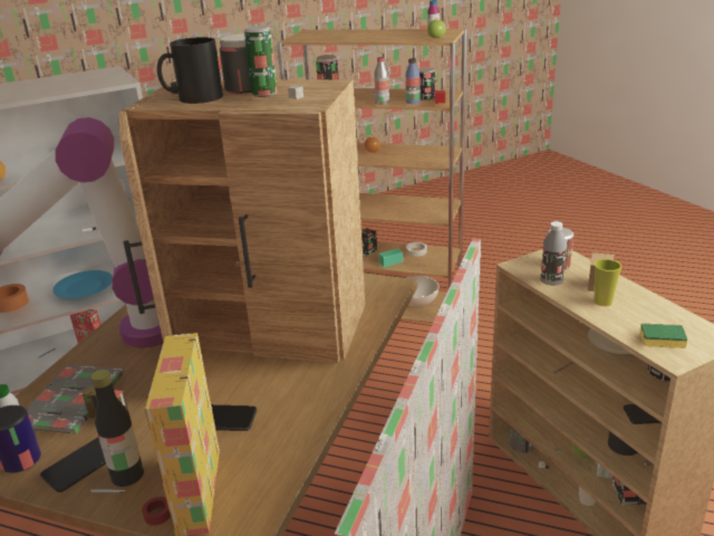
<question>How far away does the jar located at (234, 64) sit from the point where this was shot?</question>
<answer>57.7 inches</answer>
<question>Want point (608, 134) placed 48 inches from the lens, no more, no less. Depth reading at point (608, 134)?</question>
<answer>177.6 inches</answer>
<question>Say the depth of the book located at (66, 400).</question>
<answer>59.6 inches</answer>
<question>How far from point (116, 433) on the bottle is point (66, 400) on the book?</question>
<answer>13.2 inches</answer>
